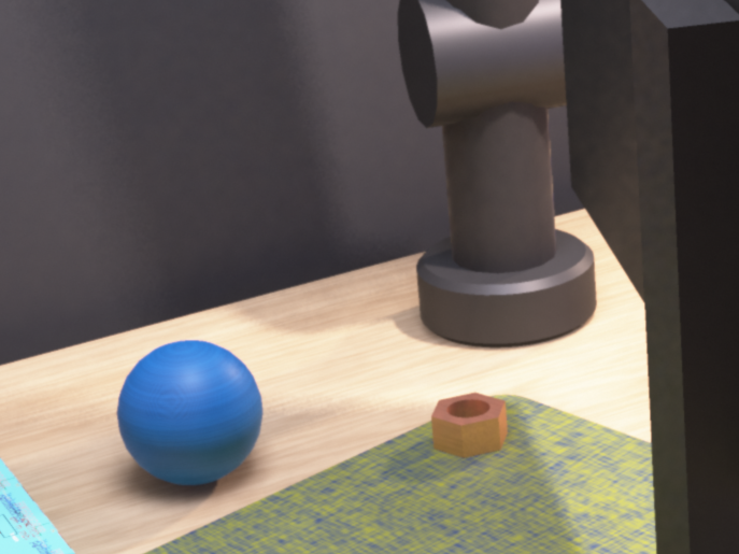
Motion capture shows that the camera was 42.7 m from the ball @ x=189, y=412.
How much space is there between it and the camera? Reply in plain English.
Roughly 42.7 inches. The 42.7 m figure must have the wrong number or unit.
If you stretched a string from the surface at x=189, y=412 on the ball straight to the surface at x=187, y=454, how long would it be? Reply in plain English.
About 0.8 inches, straight-line.
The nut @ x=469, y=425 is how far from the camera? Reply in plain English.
Close to 44 inches.
